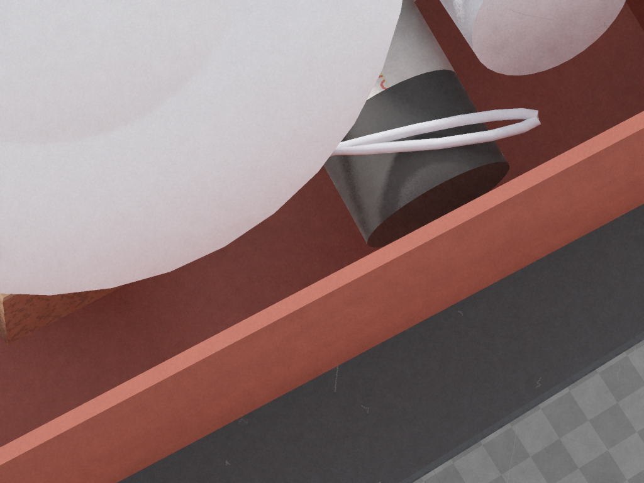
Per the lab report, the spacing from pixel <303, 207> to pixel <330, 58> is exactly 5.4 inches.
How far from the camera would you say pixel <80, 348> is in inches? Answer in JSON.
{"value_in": 25.2}
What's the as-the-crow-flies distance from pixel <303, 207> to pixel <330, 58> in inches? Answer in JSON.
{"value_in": 5.4}
